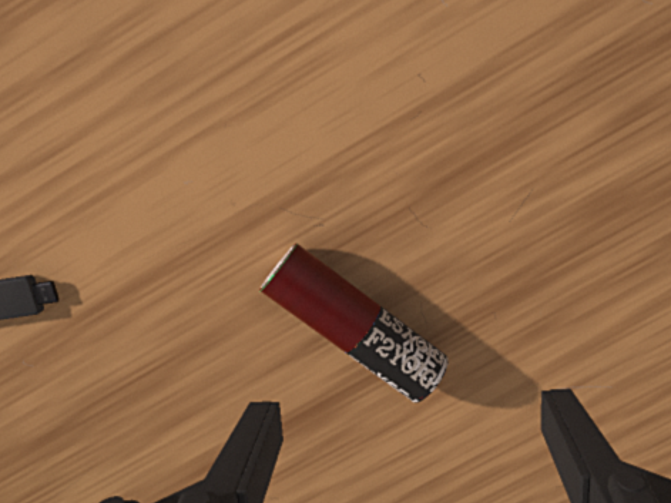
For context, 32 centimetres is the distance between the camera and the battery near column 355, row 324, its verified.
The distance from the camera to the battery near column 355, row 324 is 32 centimetres.
